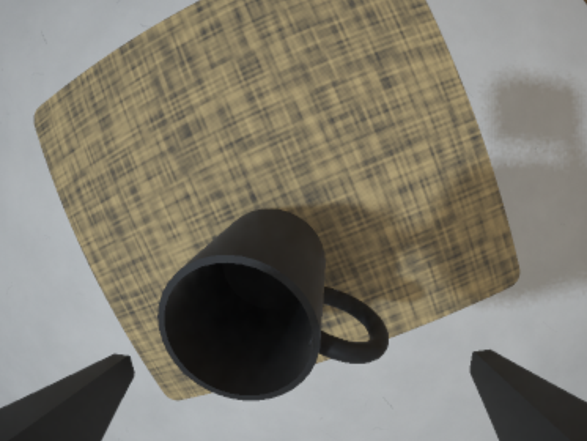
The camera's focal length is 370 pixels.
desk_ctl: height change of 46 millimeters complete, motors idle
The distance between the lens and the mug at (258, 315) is 222 millimeters.
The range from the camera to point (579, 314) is 216 millimeters.
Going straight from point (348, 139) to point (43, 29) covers 242 millimeters.
